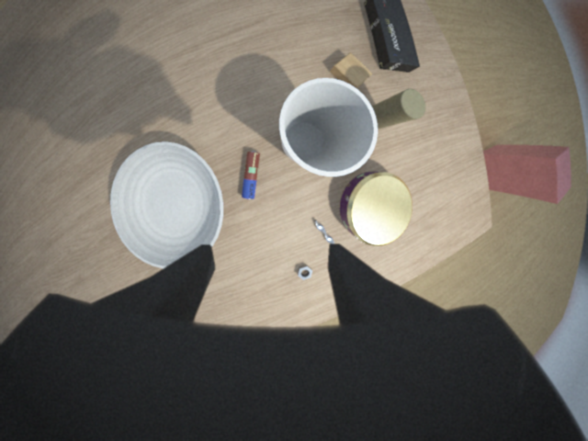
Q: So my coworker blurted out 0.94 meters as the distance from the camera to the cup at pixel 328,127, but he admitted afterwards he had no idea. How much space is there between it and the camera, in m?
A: 0.23 meters.
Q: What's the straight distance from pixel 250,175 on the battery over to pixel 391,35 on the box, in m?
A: 0.24 meters.
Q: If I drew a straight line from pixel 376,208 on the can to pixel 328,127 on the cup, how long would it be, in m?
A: 0.1 meters.
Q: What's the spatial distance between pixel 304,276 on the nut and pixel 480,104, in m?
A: 1.6 meters.
